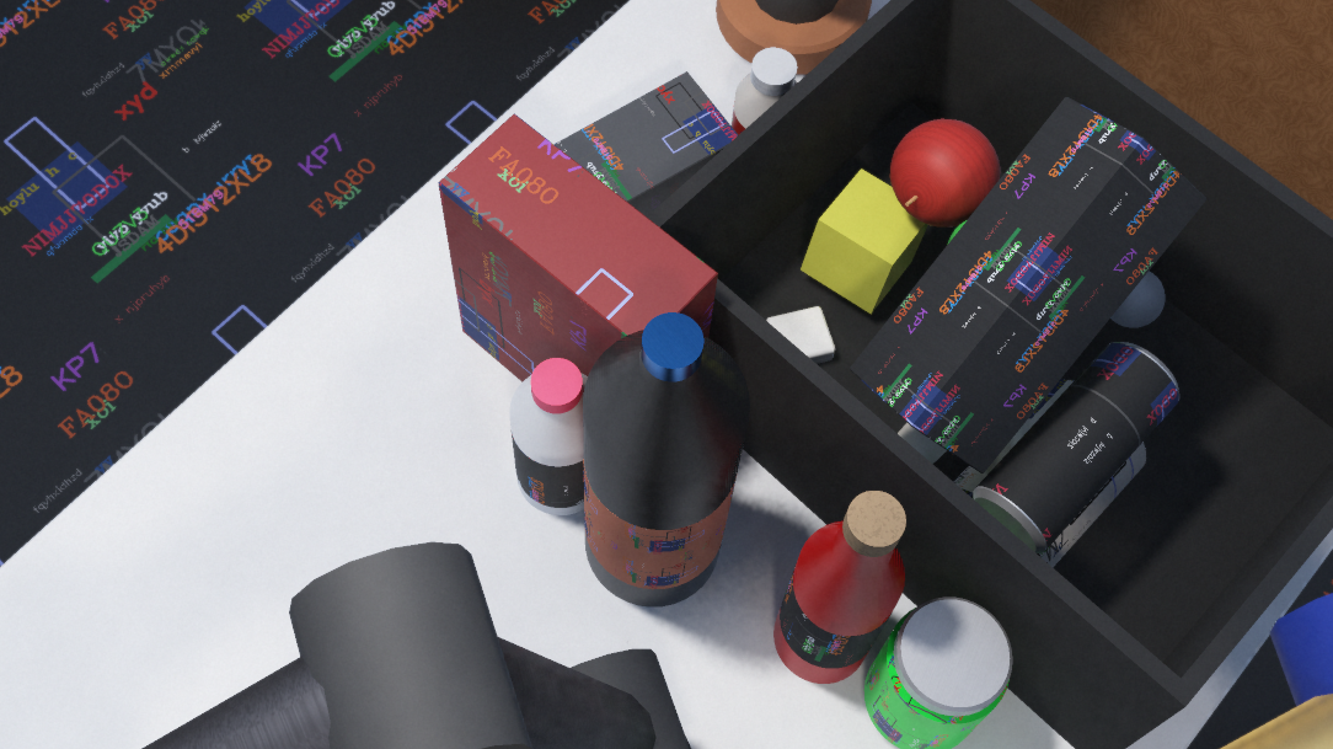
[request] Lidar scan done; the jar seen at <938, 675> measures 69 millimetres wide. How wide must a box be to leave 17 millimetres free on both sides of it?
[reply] 103 millimetres
